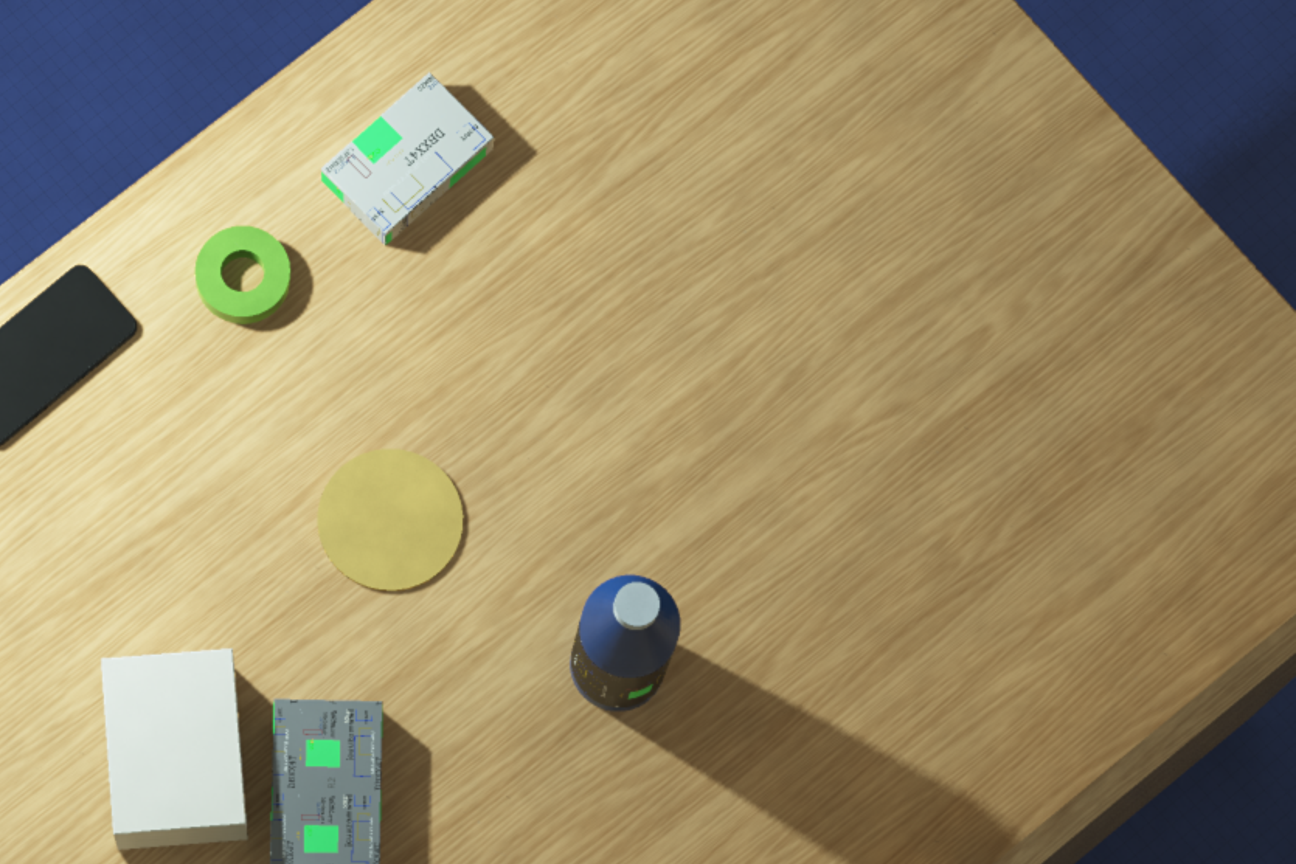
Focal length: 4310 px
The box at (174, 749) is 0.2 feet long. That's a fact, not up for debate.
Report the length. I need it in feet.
0.2 feet end to end.

